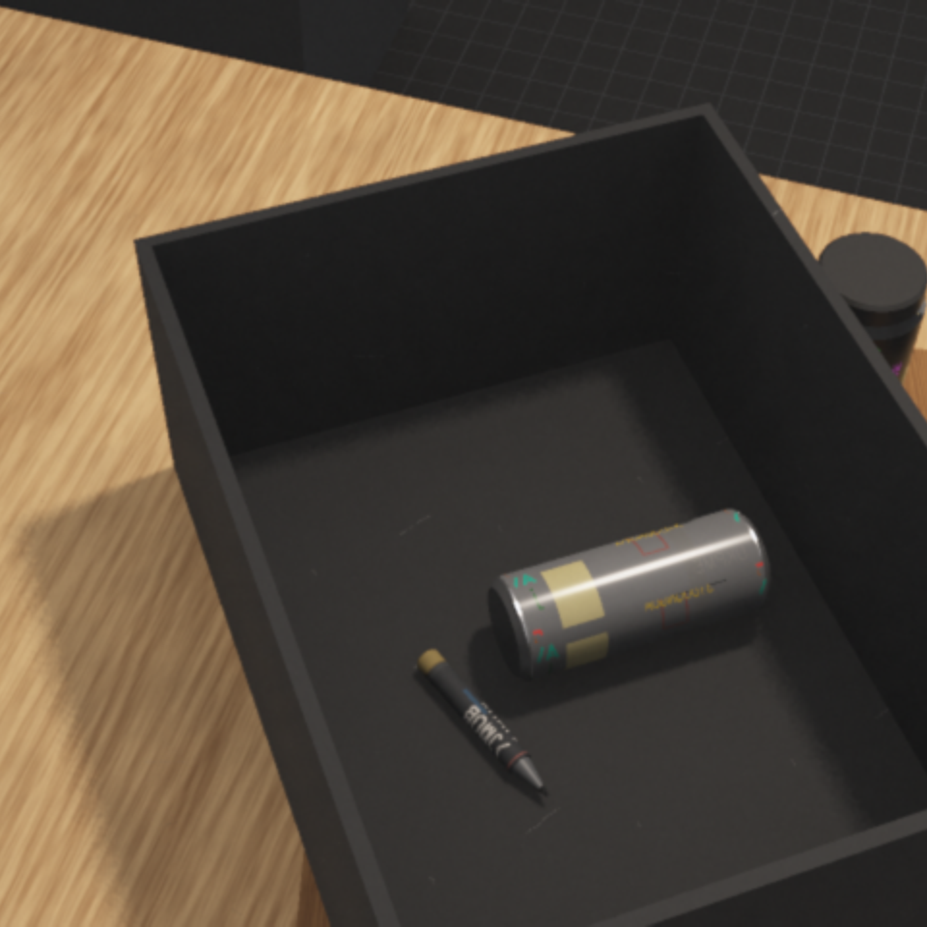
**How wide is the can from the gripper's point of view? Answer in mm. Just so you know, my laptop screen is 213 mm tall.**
51 mm.

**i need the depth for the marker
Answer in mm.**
881 mm.

